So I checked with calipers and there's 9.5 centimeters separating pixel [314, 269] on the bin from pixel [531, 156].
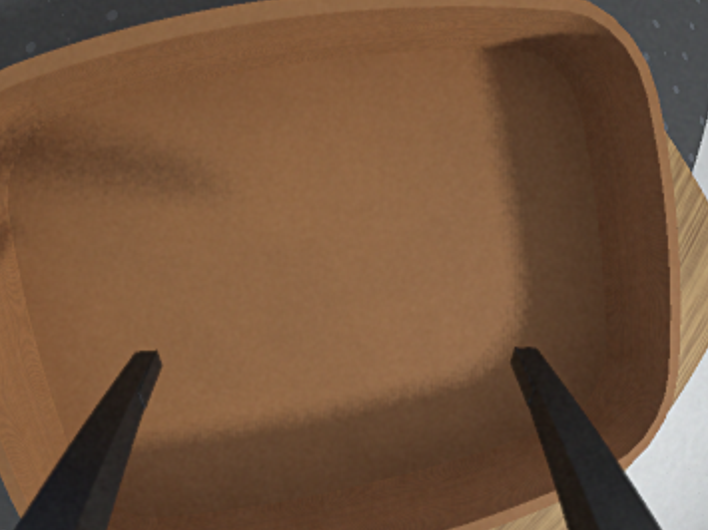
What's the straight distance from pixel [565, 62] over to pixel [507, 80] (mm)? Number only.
27

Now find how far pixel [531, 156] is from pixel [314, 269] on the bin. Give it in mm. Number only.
95

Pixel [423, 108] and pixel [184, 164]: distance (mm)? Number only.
86

